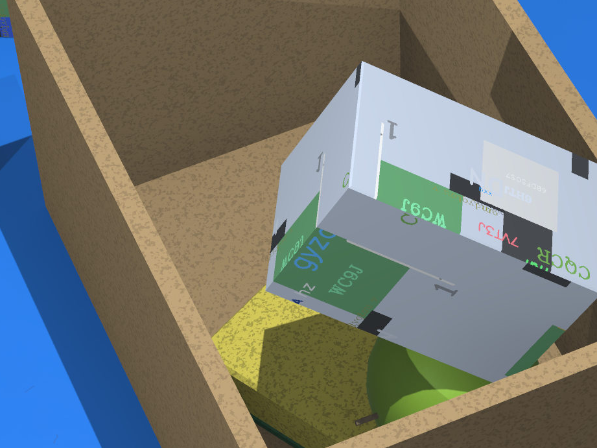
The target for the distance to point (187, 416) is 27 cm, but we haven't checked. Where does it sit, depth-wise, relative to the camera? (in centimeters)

The range from the camera to point (187, 416) is 110.9 cm.

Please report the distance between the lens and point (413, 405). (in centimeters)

In camera coordinates, point (413, 405) has a depth of 109 cm.

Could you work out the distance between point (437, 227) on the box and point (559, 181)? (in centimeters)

The straight-line distance between point (437, 227) on the box and point (559, 181) is 7.2 cm.

